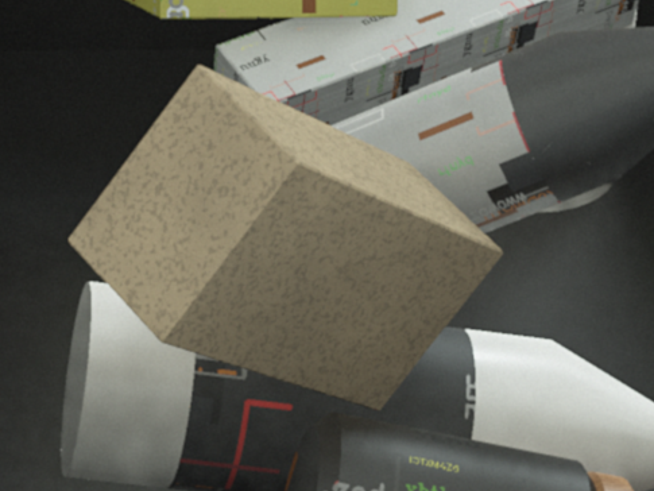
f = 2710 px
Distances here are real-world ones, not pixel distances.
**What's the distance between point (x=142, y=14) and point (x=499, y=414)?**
44 cm

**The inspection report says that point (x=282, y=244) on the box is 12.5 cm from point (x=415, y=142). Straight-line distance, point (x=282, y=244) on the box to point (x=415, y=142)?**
12.5 cm

